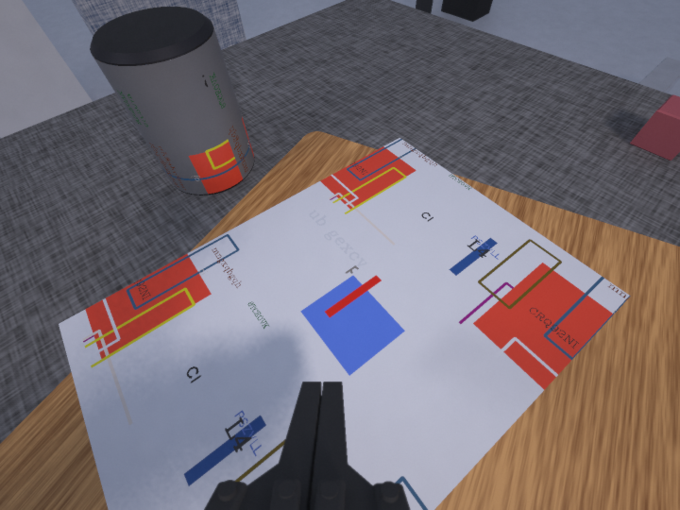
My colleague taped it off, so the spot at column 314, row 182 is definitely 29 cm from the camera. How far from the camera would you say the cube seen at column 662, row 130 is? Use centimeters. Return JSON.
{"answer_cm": 28.1}
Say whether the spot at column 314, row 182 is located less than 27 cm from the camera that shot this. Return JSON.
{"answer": false}
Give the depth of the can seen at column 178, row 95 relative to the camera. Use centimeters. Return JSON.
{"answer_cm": 21.2}
